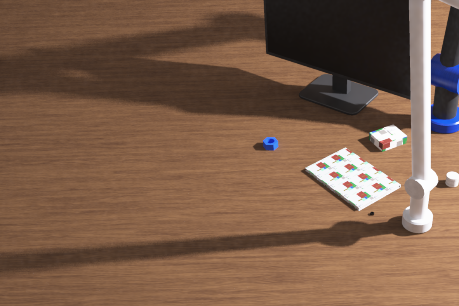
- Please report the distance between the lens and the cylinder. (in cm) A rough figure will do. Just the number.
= 190
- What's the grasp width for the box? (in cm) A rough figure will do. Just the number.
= 9
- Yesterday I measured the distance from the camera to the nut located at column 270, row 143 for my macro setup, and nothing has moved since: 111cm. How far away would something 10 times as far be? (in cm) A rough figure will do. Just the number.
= 1110
